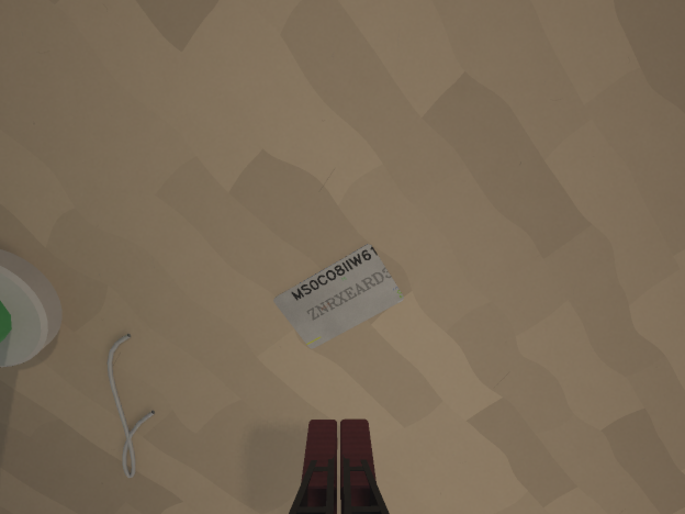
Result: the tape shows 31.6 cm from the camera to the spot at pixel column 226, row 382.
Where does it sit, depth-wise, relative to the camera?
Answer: 31.6 cm.
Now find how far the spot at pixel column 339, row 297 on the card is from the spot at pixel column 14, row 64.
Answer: 23.1 cm.
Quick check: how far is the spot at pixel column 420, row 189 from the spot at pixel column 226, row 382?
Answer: 20.2 cm.
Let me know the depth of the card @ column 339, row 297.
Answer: 29 cm.
